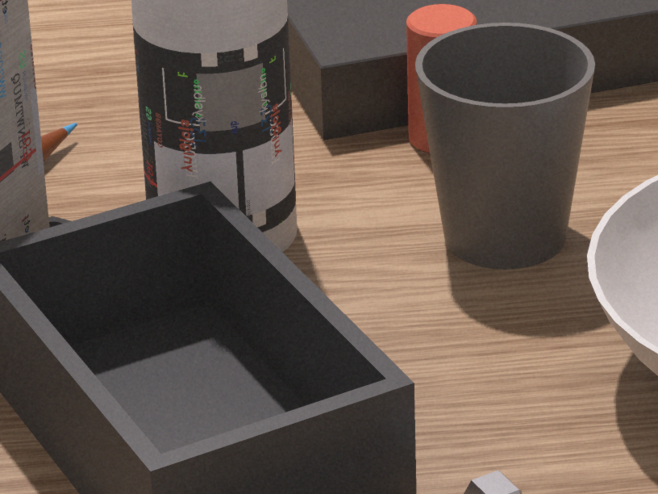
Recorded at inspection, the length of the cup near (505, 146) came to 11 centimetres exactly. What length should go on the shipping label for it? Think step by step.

True size ≈ 11.0 cm (from the question)
There's nothing to calculate: the length is 11.0 cm.
